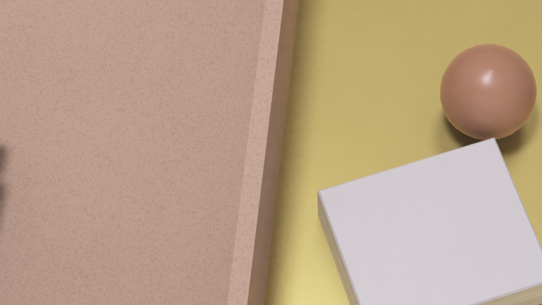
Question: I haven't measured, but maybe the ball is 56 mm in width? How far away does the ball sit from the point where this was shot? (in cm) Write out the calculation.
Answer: Real size ≈ 4.2 cm
Endpoints: (440, 91), (536, 91)
Size in the image = 536 - 440 = 96 px
Focal length ≈ 1420 px
Distance from the camera = focal length × real size / size in the image = 1420 × 4.2 / 96 = 62.1 cm
